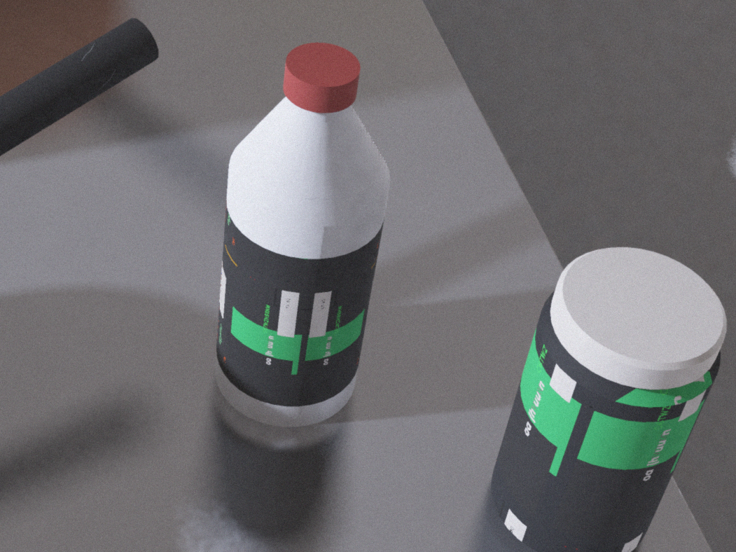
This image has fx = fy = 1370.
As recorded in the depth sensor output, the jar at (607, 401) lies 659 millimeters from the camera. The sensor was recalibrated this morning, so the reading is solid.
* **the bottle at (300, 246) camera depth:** 702 millimeters
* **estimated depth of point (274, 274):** 718 millimeters
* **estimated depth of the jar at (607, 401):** 659 millimeters
